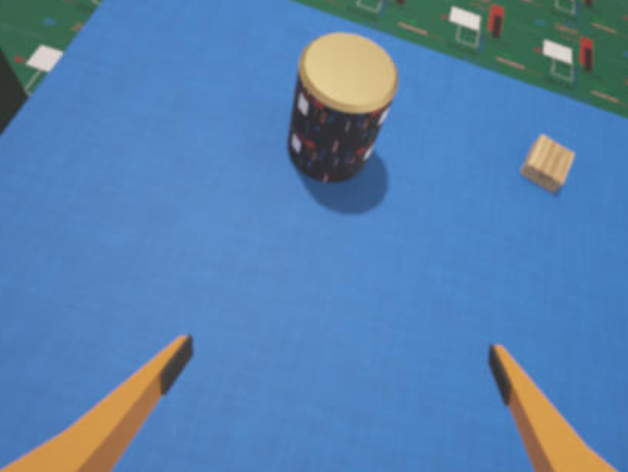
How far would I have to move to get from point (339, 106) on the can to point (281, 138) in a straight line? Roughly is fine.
12cm
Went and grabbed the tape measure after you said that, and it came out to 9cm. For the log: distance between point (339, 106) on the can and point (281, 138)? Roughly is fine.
9cm
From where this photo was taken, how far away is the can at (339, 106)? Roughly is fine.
26cm
